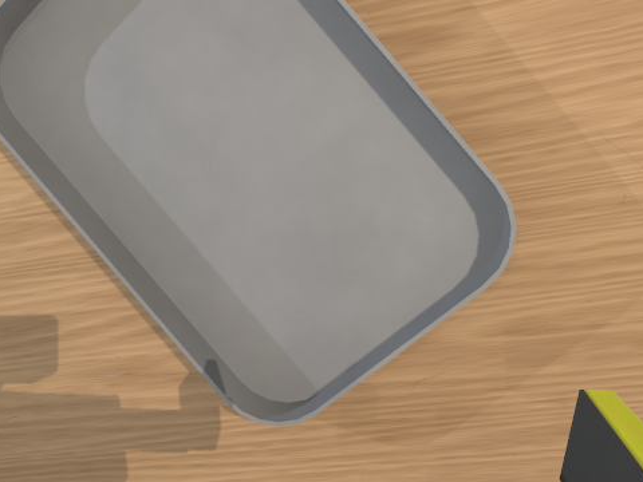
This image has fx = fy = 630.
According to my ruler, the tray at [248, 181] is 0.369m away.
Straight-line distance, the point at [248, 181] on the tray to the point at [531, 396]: 0.205m.
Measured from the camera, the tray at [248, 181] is 0.369m away.
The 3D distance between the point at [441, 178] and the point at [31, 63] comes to 0.254m.
